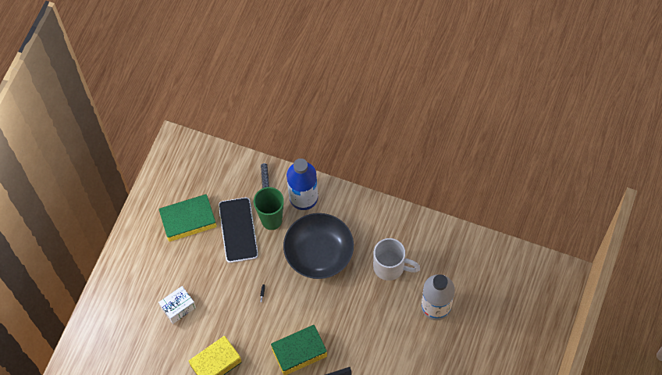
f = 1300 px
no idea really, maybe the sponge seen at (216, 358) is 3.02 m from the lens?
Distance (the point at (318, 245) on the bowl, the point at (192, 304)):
0.31 m
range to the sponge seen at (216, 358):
2.73 m
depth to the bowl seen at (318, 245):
2.87 m
